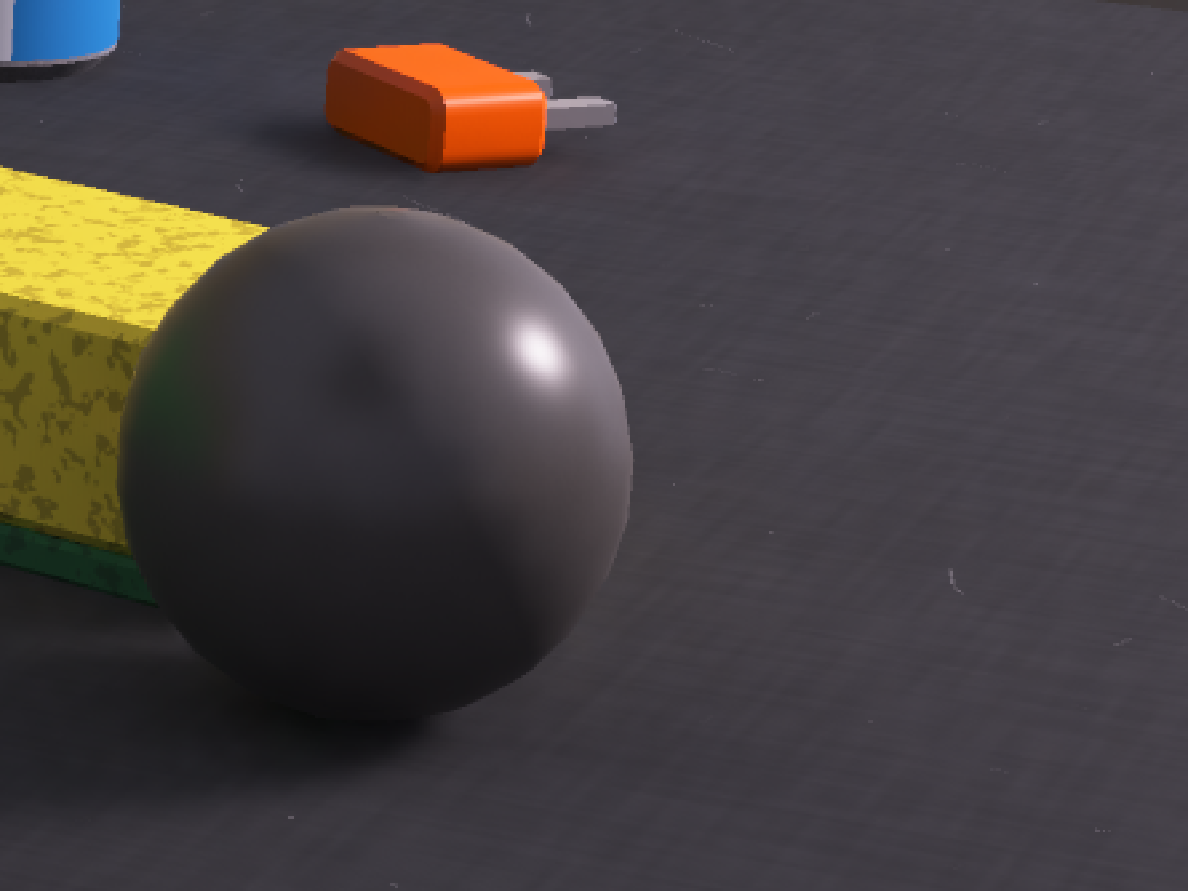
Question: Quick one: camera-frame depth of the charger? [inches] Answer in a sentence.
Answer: In camera coordinates, the charger has a depth of 42.3 inches.

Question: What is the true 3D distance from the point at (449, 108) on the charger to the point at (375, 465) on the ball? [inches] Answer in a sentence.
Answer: The direct distance between the point at (449, 108) on the charger and the point at (375, 465) on the ball works out to 13.5 inches.

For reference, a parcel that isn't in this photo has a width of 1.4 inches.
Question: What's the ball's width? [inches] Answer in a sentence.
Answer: The ball has a width of 2.6 inches.

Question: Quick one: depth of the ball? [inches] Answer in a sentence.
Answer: The z-distance from the camera to the ball is 29.1 inches.

